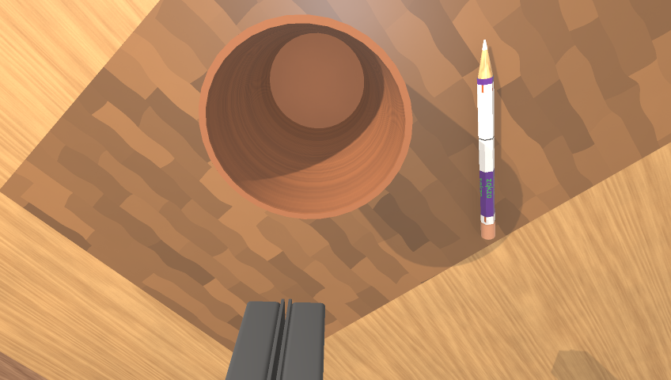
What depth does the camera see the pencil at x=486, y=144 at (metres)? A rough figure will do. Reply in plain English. Its depth is about 0.25 meters.
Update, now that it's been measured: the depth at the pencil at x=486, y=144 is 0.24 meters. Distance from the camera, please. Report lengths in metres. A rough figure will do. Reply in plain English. Based on your figure, 0.24 meters.
